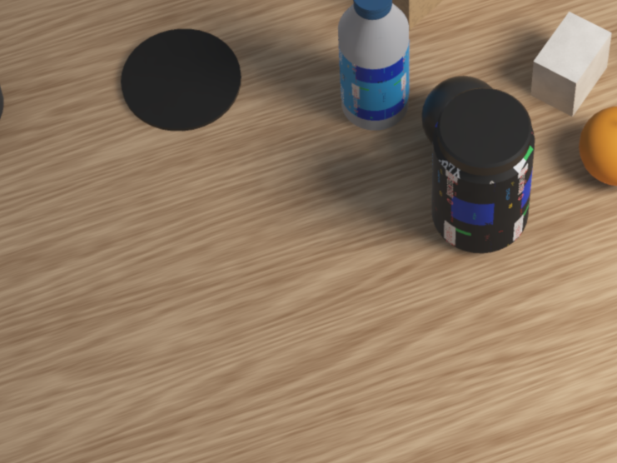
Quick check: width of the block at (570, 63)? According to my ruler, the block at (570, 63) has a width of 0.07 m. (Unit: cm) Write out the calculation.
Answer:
Physical size = 7.0 cm (your figure)
There's nothing to calculate: the width is 7.0 cm.
